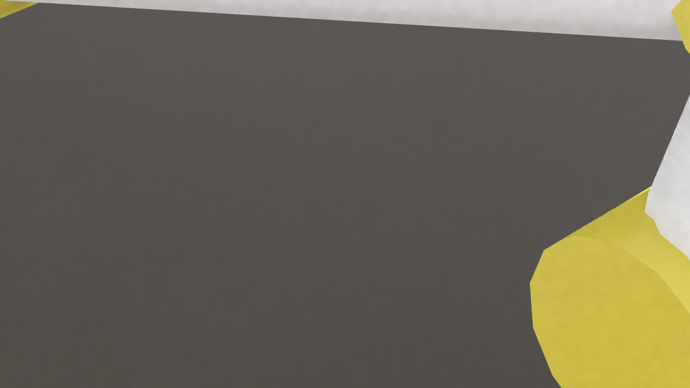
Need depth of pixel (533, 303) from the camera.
468 mm

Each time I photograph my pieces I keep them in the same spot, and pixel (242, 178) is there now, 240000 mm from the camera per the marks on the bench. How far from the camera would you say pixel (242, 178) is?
That 240000 mm doesn't fit this picture. I'd estimate 900 mm.

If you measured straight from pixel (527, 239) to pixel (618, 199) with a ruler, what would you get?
54 mm

